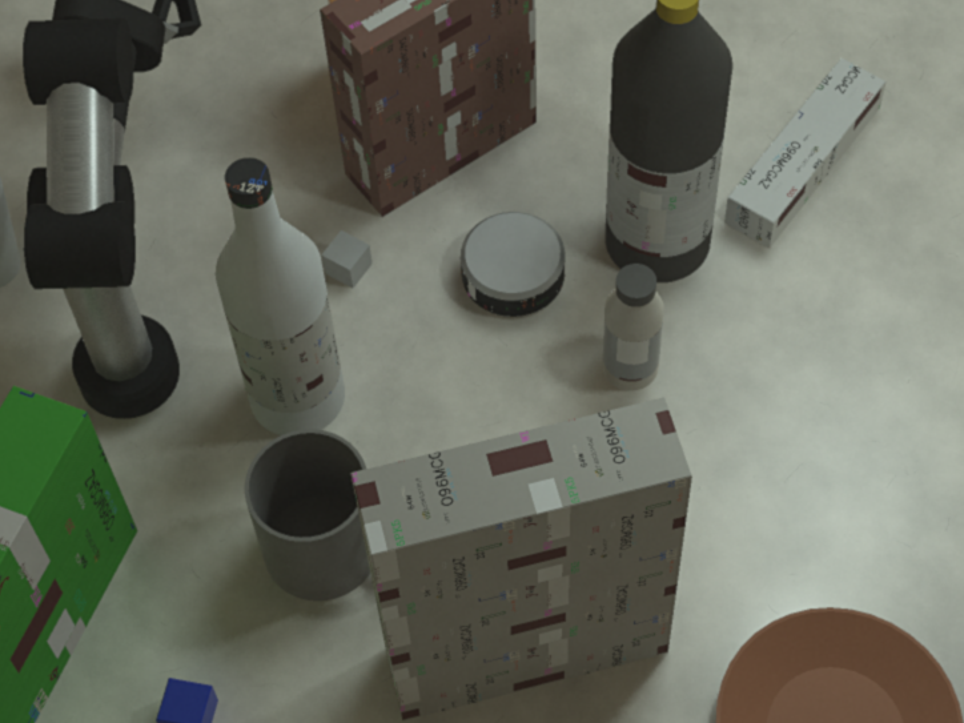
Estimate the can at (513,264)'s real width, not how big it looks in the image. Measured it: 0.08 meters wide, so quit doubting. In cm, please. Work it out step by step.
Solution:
Real size ≈ 8.0 cm (your figure)
So the width is 8.0 cm.
